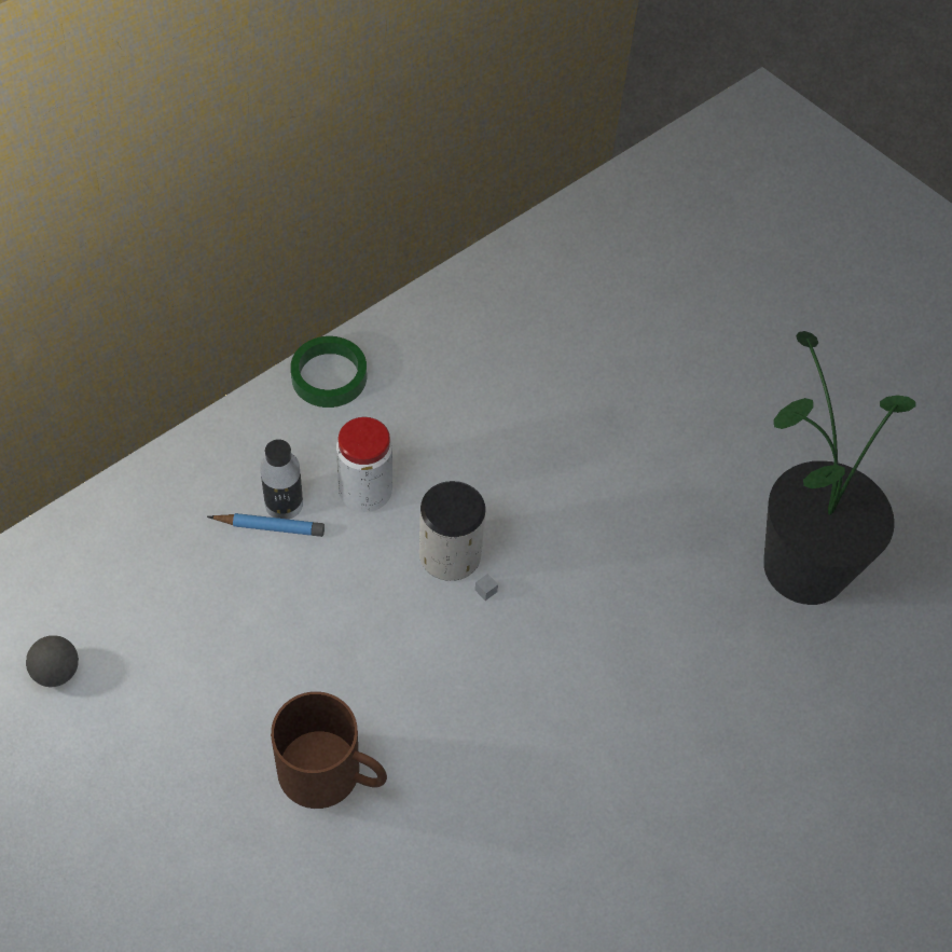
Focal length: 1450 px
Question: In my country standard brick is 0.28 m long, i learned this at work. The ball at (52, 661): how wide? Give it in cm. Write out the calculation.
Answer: Depth ≈ 159.3 cm
Endpoints: (26, 660), (78, 660)
Size in the image = 78 - 26 = 52 px
Actual size = depth * size in the image / focal length = 159.3 * 52 / 1450 = 5.7 cm
